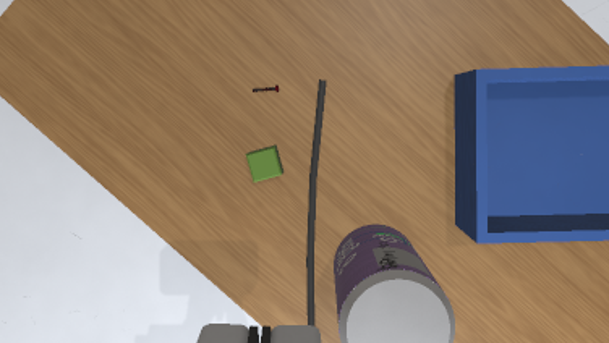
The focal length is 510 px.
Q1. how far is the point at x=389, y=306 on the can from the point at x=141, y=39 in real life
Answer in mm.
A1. 270

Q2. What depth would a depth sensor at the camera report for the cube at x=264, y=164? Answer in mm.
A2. 380

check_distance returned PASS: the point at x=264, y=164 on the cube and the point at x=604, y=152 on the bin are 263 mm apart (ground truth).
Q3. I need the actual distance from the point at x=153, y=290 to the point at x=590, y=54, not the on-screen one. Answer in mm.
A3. 392

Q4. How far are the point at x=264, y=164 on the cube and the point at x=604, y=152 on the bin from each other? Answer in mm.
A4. 263

